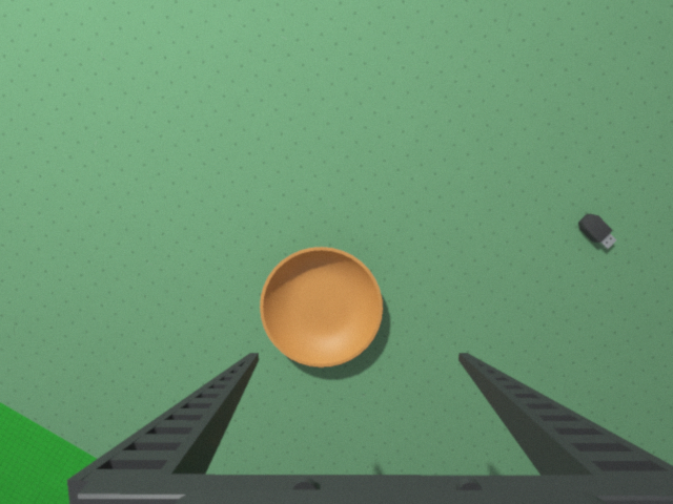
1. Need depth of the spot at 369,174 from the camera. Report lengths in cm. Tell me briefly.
Depth: 30.9 cm.
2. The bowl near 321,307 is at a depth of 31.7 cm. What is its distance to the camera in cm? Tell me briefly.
Depth: 31.7 cm.
